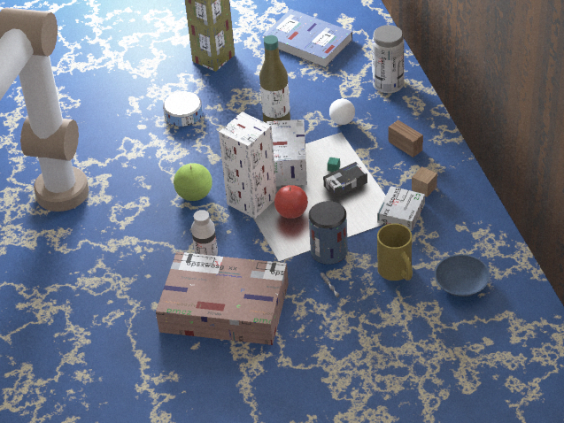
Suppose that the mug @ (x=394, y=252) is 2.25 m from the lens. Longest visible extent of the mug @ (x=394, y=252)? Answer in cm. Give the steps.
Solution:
Depth ≈ 225.0 cm (as stated)
Edge pixels: (394, 223), (394, 280)
Size in pixels = 280 - 223 = 57 px
Focal length ≈ 1380 px
Actual size = depth × size in pixels / focal length = 225.0 × 57 / 1380 = 9.3 cm
